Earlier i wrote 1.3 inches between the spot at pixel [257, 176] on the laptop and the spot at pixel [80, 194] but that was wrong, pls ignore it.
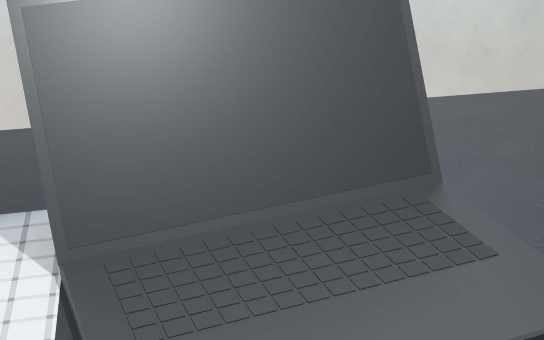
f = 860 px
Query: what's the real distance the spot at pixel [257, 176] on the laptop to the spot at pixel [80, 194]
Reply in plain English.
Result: Taking depth into account, the spot at pixel [257, 176] on the laptop and the spot at pixel [80, 194] are 5.5 inches apart.
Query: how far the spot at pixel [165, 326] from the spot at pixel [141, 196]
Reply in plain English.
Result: Going straight from the spot at pixel [165, 326] to the spot at pixel [141, 196] covers 5.2 inches.
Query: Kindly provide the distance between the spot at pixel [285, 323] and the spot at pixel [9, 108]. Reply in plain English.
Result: Straight-line distance, the spot at pixel [285, 323] to the spot at pixel [9, 108]: 23.6 inches.
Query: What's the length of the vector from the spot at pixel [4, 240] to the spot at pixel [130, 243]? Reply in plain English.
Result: The segment joining the spot at pixel [4, 240] and the spot at pixel [130, 243] has a length of 4.6 inches.
